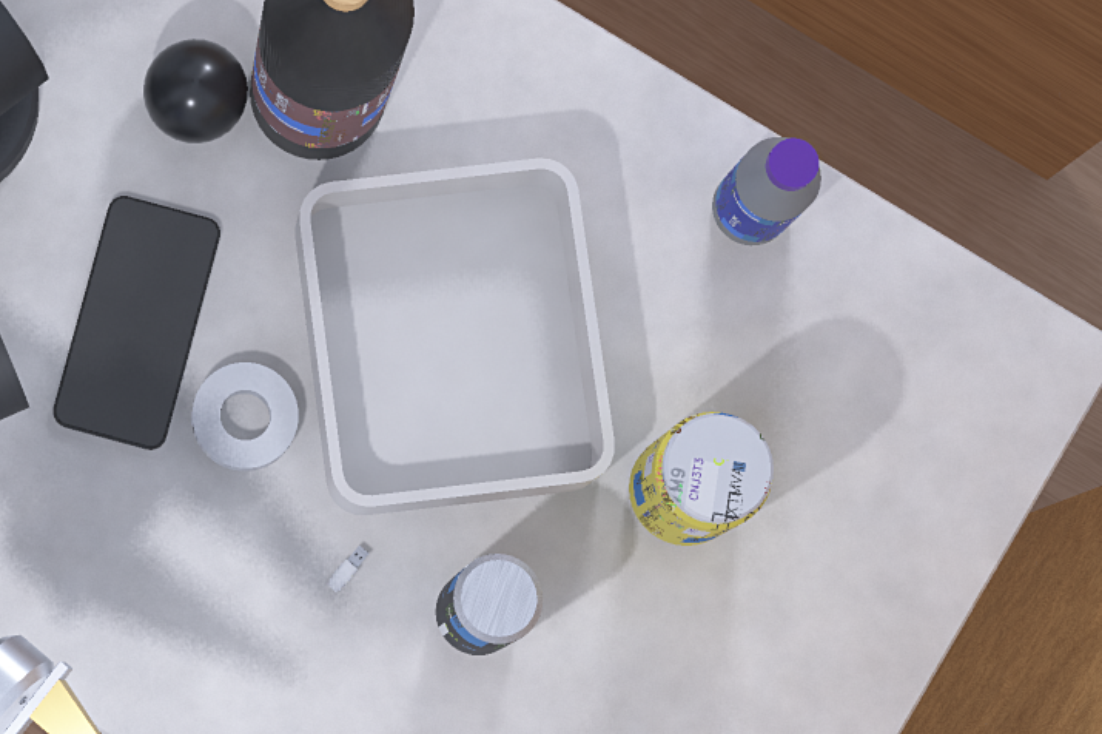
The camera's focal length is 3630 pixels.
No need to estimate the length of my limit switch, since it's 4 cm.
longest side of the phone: 15 cm
